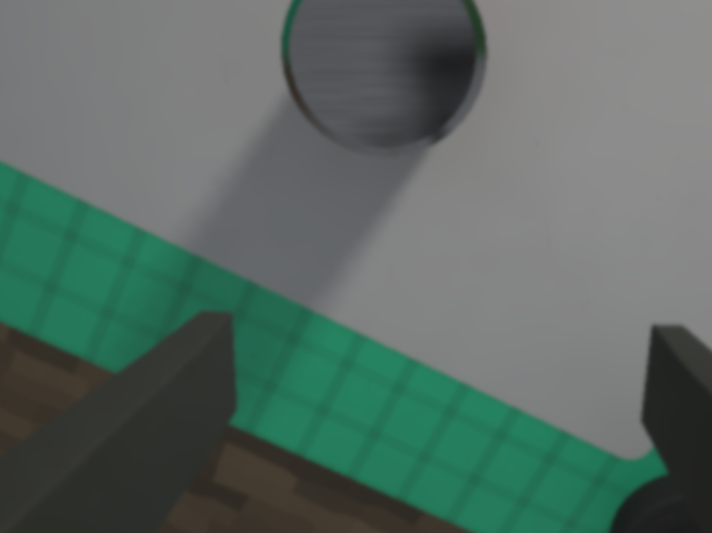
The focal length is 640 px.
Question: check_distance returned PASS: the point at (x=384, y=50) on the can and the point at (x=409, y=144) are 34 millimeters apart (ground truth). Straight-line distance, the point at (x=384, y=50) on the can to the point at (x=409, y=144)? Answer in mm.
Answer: 34 millimeters

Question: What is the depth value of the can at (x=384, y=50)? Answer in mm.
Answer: 221 millimeters

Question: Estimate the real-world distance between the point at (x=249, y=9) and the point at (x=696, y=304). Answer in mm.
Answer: 288 millimeters

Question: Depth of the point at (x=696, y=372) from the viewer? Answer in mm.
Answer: 96 millimeters

